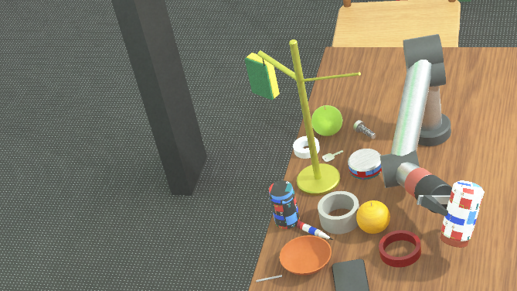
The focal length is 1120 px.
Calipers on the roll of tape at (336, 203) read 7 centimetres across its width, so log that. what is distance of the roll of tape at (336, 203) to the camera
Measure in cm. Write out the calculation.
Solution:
Real size = 7.0 cm (your figure)
Edges: (318, 212), (356, 212)
Size in the image = 356 - 318 = 38 px
Depth = focal length * real size / size in the image = 1120 * 7.0 / 38 = 206.3 cm
